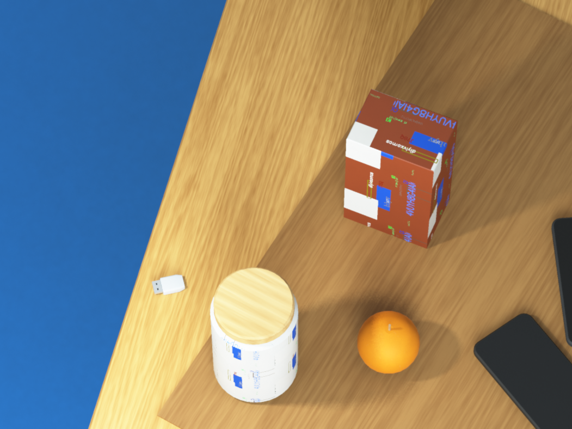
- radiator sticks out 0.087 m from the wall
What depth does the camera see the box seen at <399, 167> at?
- approximately 2.77 m
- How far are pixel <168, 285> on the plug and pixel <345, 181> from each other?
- approximately 0.21 m
